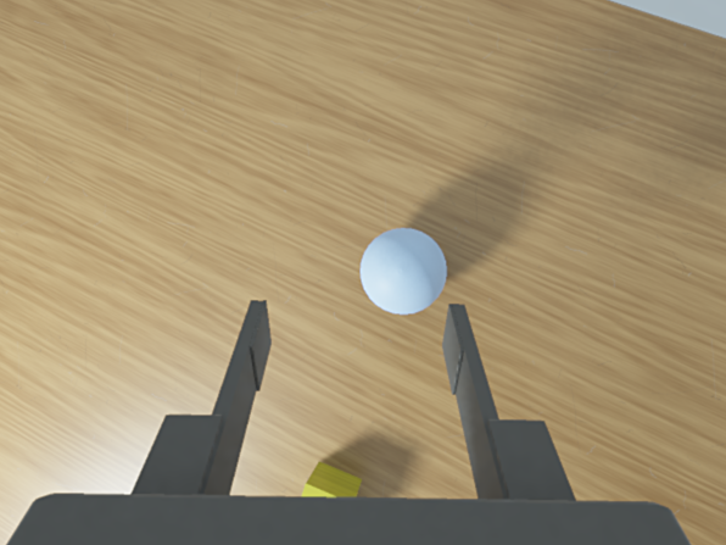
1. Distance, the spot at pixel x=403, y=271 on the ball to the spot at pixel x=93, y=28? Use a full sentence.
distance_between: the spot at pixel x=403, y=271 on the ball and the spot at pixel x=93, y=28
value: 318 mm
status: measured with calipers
The straight-line distance between the spot at pixel x=403, y=271 on the ball and the spot at pixel x=93, y=28 is 318 mm.
